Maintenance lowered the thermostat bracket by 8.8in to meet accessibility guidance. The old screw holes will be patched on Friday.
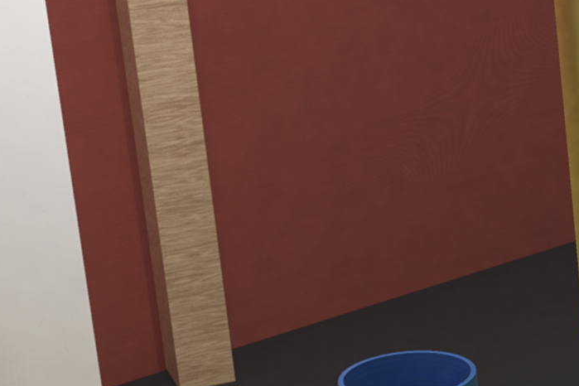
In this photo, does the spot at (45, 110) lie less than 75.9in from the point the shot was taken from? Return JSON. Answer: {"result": false}
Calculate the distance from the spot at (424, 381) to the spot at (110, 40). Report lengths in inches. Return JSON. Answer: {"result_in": 120.7}
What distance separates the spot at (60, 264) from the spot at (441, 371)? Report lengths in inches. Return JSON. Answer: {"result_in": 80.3}
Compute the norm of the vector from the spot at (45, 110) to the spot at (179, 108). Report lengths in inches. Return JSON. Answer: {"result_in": 39.1}
